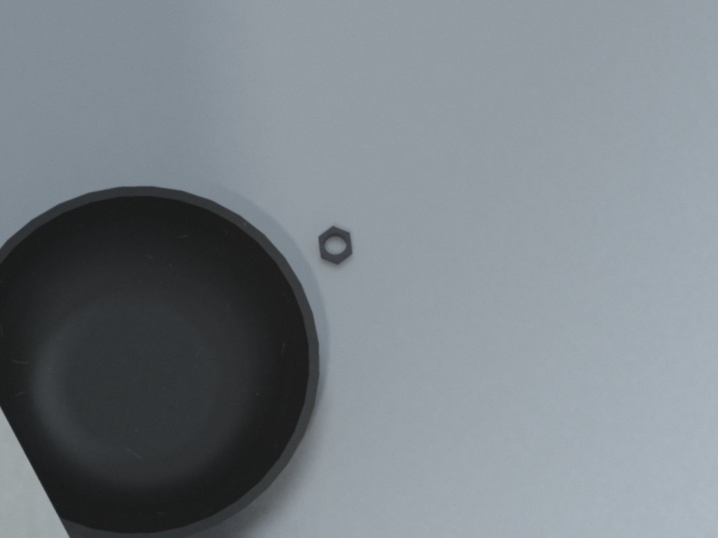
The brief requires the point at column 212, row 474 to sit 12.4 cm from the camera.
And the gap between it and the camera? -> 105.4 cm
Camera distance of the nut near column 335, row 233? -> 107.7 cm
